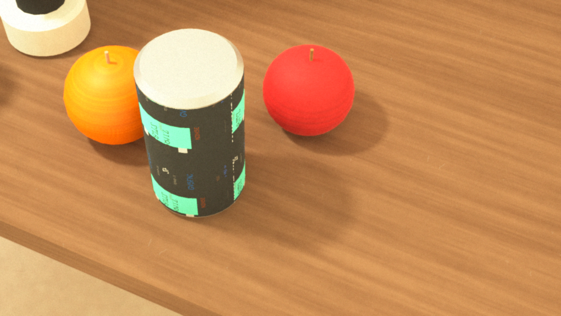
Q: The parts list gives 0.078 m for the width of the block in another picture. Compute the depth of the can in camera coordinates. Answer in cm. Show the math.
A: Real span ≈ 6.3 cm
Opposite edges: (142, 123), (244, 122)
Span in pixels = √((244 − 142)² + (123 − 122)²) = 102 px
Focal length ≈ 780 px
Depth = focal length × real span ÷ span in pixels = 780 × 6.3 ÷ 102 = 48.2 cm
